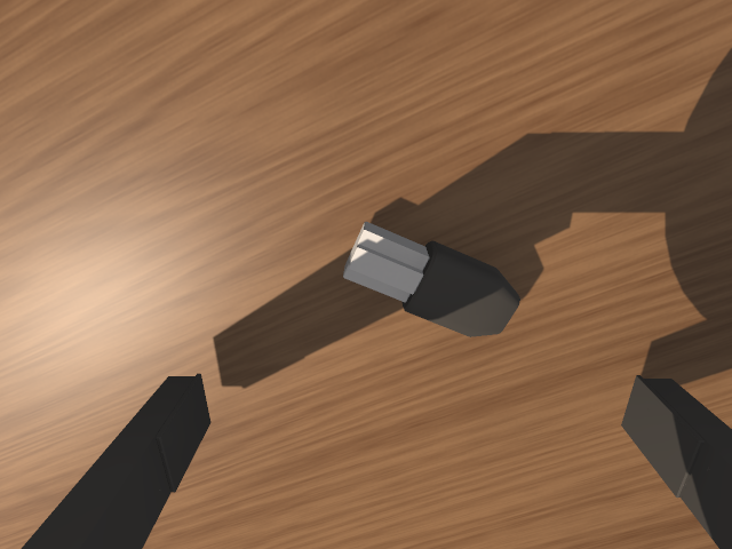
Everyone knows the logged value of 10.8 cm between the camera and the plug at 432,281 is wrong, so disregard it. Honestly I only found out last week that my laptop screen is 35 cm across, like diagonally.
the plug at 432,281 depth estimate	8.4 cm.
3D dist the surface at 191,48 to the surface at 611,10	7.9 cm.
